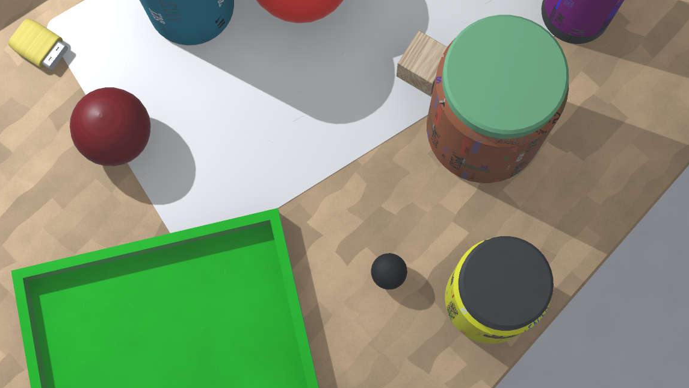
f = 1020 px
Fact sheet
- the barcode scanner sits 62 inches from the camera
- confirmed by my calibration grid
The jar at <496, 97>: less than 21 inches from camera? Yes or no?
no
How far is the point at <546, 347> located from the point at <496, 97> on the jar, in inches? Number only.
43
